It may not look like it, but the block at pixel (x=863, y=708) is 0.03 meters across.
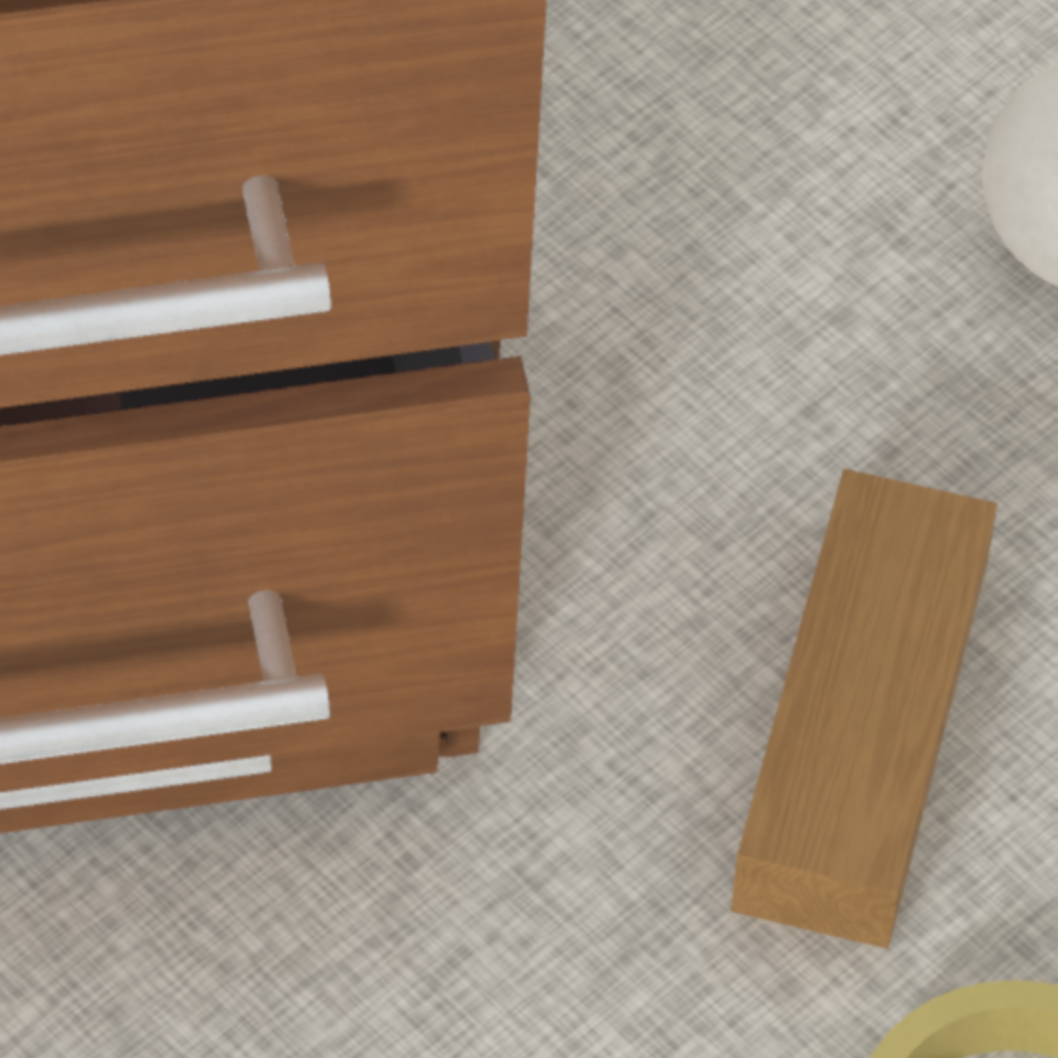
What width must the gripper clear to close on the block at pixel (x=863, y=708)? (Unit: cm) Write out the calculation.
Real size = 3.0 cm, as given
Answer: 3.0 cm
